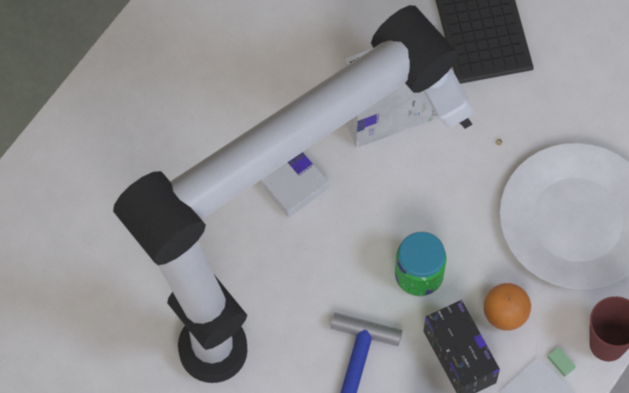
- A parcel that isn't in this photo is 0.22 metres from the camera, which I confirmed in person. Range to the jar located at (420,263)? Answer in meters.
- 3.2 metres
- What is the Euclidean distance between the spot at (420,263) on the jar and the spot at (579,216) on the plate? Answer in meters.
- 0.3 metres
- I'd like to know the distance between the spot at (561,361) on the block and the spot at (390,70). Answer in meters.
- 0.68 metres
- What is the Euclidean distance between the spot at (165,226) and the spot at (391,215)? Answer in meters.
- 0.8 metres
